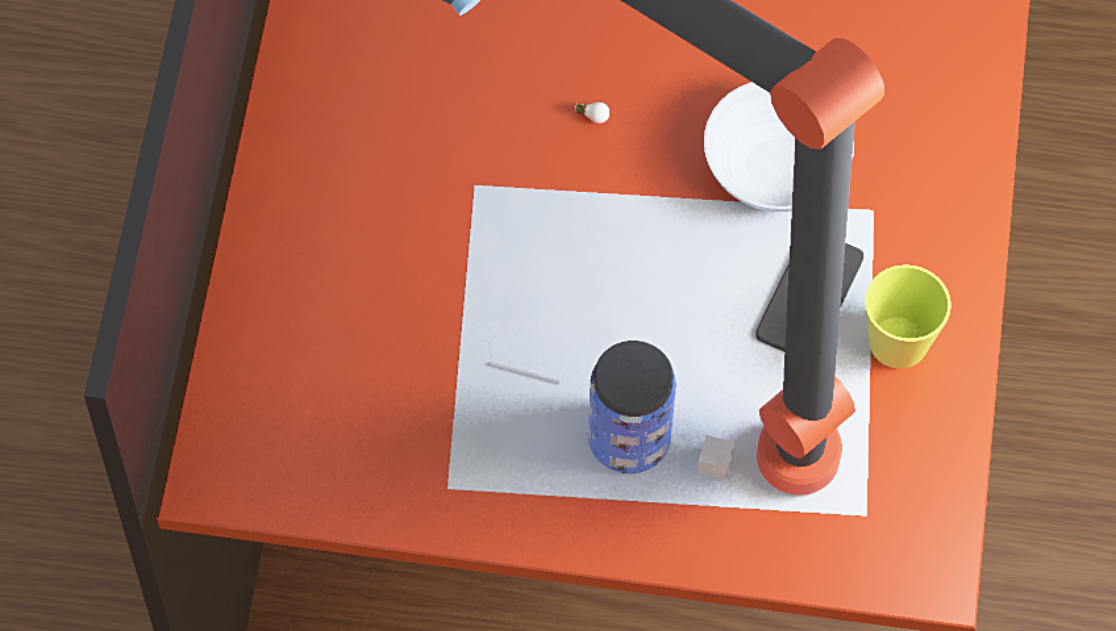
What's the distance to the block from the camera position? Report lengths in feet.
Around 11 feet.
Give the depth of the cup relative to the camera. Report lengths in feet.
Around 11 feet.
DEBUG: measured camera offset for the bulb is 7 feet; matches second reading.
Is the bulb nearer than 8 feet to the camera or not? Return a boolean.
True
